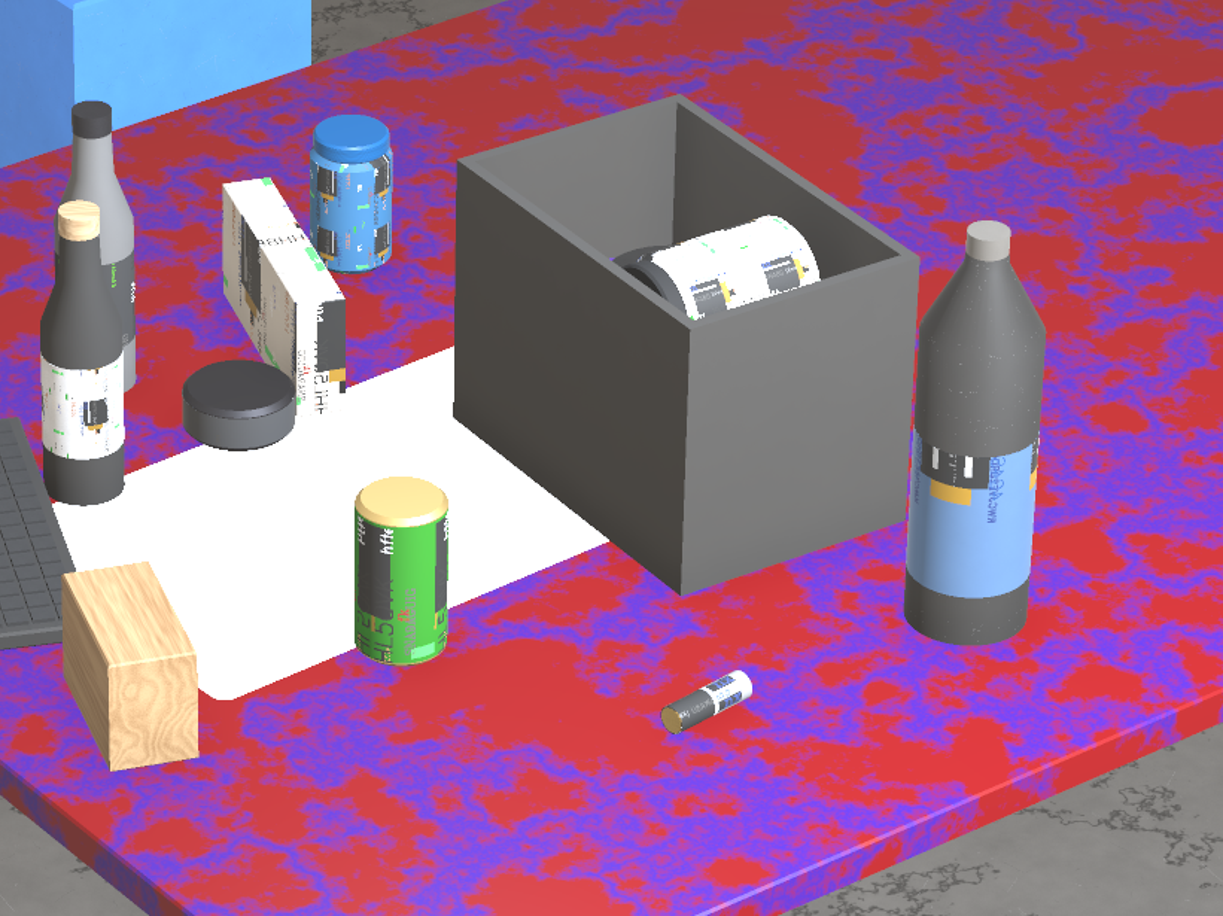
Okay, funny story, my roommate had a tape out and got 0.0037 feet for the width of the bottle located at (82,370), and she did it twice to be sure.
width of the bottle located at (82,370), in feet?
It looks closer to 0.2 feet, so I'd double-check that 0.0037 feet.
